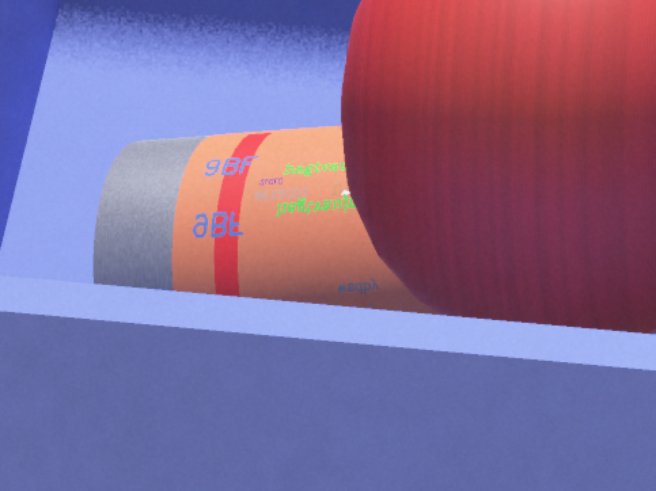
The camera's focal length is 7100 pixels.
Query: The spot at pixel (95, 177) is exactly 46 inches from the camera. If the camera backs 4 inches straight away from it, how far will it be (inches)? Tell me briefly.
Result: That comes to 50 inches.
